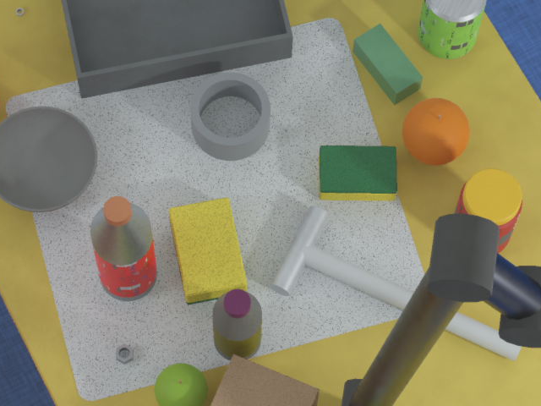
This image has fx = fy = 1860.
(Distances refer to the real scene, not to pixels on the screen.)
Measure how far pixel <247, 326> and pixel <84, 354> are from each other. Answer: 22cm
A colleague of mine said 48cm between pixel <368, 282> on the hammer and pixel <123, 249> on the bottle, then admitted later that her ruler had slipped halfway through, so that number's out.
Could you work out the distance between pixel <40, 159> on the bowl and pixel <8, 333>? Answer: 80cm
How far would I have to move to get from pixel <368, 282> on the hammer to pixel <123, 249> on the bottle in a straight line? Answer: 31cm
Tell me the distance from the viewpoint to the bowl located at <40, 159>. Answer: 226cm
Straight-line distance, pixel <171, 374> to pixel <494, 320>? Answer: 39cm
